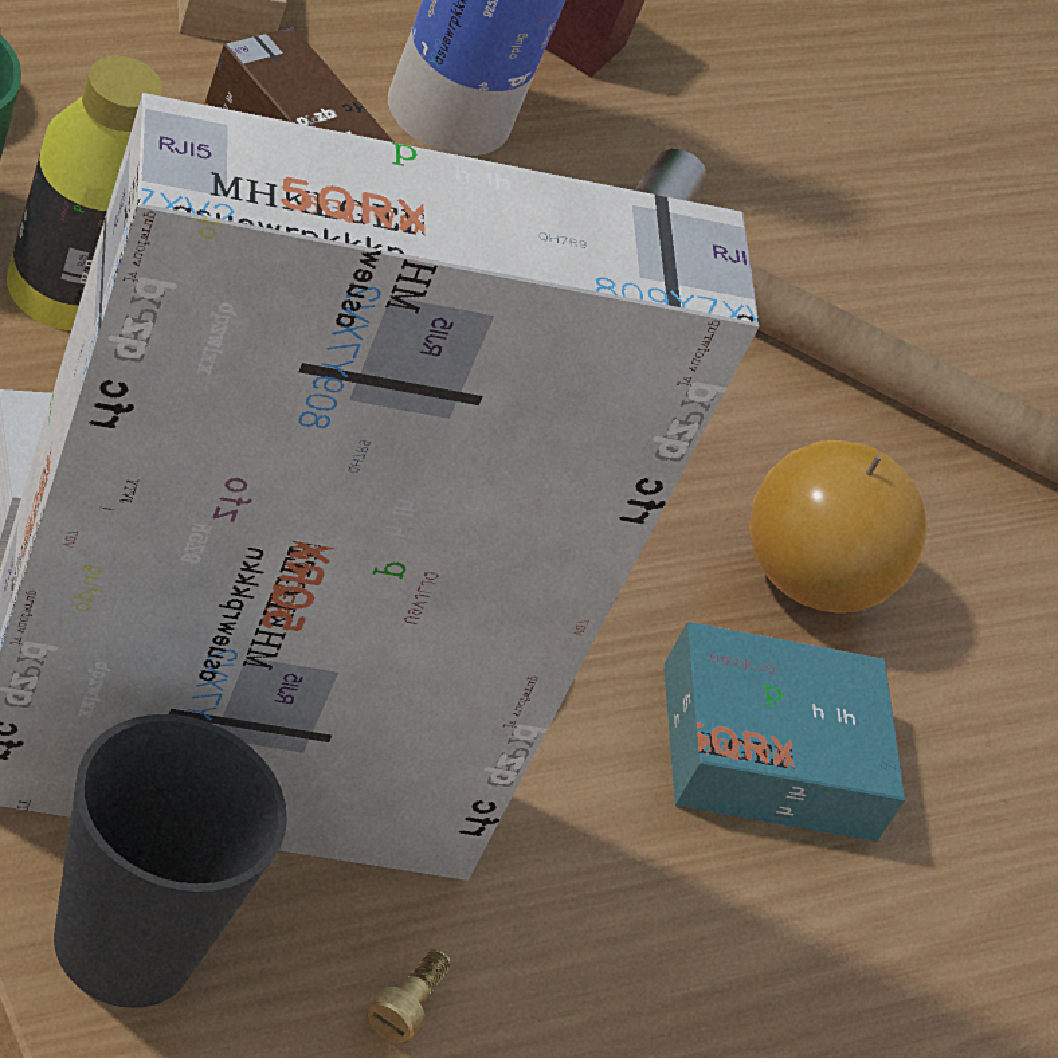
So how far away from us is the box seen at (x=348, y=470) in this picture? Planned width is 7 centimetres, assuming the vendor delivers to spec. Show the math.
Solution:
Physical size ≈ 20.1 cm
Edges: (37, 443), (634, 562)
Size in the image = √((634 - 37)² + (562 - 443)²) = 609 px
Focal length ≈ 3180 px
Depth = focal length × physical size / size in the image = 3180 × 20.1 / 609 = 105.0 cm
